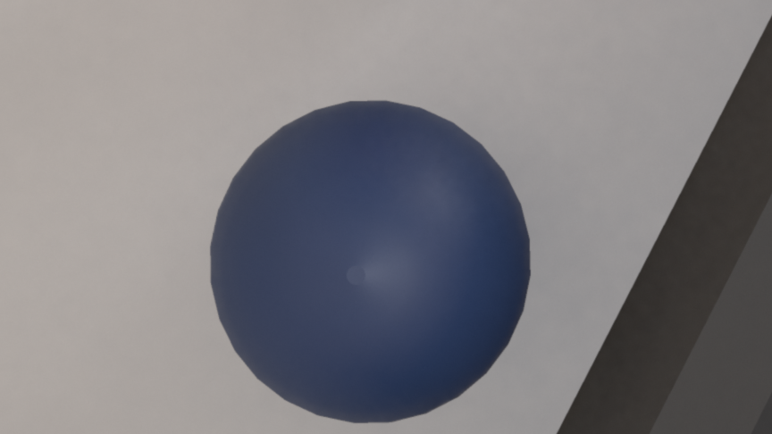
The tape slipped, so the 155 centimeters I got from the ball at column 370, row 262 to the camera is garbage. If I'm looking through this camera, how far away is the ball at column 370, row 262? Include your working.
Actual size ≈ 5.4 cm
Edge pixels: (214, 300), (525, 223)
Size in pixels = sqrt((525 - 214)^2 + (300 - 223)^2) = 320 px
Focal length ≈ 1270 px
Distance = focal length * actual size / size in pixels = 1270 * 5.4 / 320 = 21.4 cm
